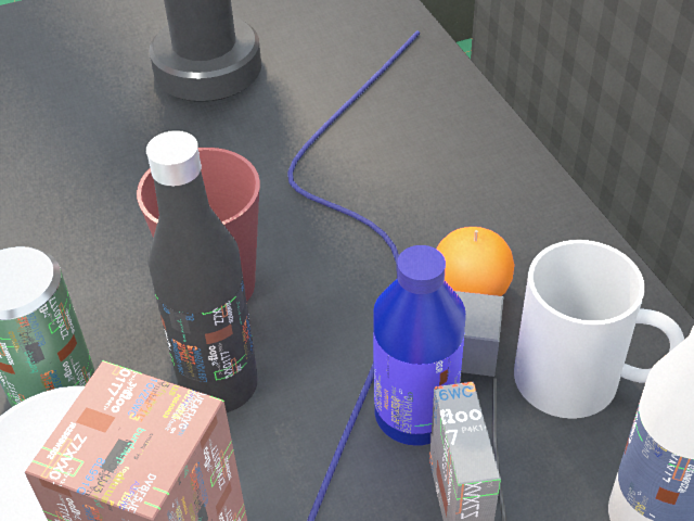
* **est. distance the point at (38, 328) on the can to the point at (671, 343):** 0.428 m
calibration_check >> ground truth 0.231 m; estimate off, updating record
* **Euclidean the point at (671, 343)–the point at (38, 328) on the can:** 0.231 m
